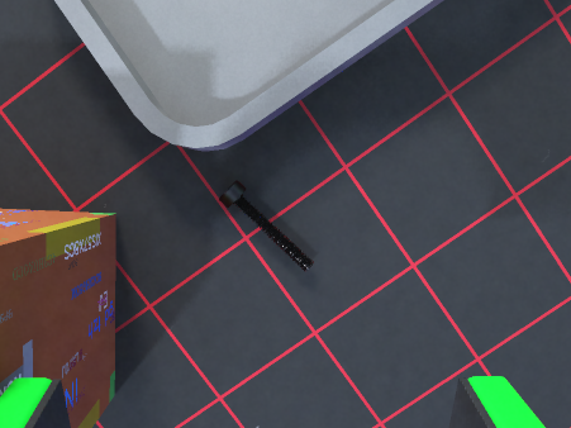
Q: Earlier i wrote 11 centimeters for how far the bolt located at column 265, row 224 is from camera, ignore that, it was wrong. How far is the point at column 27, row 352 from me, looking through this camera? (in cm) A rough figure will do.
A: 10 centimeters.
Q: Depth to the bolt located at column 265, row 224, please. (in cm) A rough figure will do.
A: 16 centimeters.
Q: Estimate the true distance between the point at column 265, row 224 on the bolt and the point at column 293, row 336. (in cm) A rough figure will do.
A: 4 centimeters.
